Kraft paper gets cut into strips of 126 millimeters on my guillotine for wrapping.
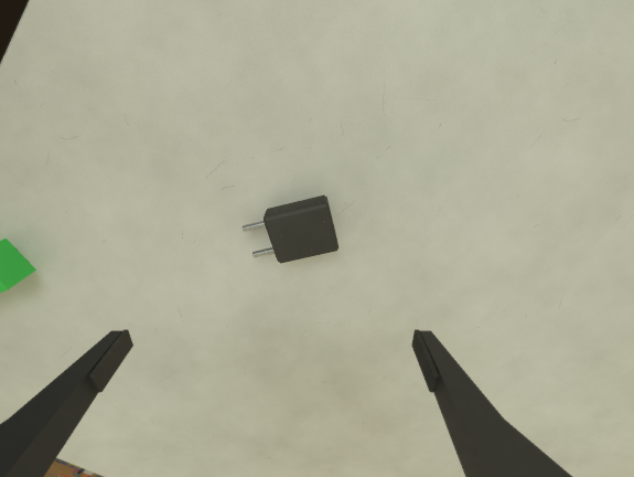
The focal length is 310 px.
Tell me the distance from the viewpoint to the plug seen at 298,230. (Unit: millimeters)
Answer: roughly 180 millimeters
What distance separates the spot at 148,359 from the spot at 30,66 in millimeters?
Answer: roughly 208 millimeters
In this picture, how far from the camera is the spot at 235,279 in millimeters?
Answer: roughly 214 millimeters
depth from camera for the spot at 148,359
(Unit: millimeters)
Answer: roughly 246 millimeters
